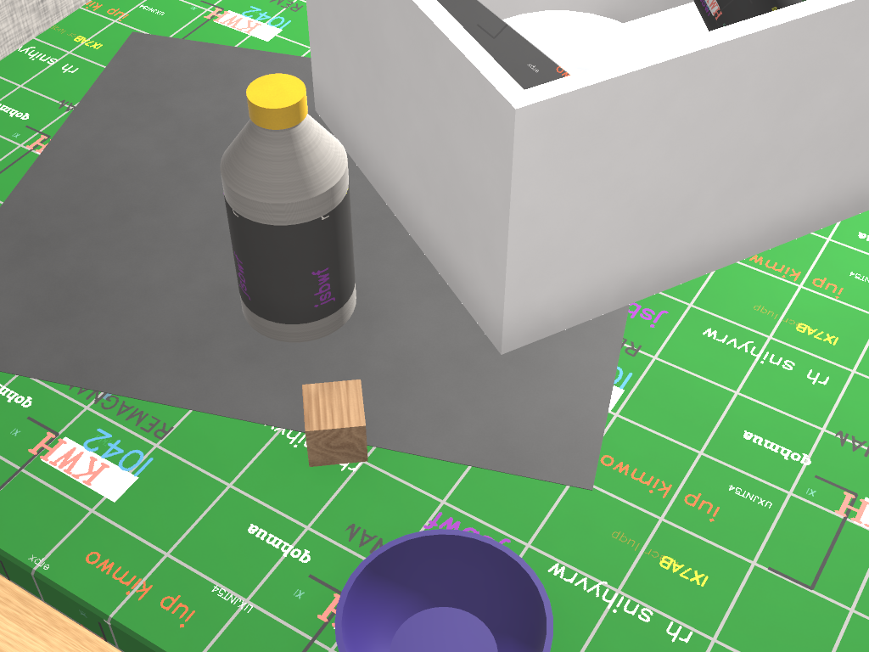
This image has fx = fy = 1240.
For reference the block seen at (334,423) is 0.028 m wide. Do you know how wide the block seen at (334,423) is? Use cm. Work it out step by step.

Real size ≈ 2.8 cm (your figure)
So the width is 2.8 cm.
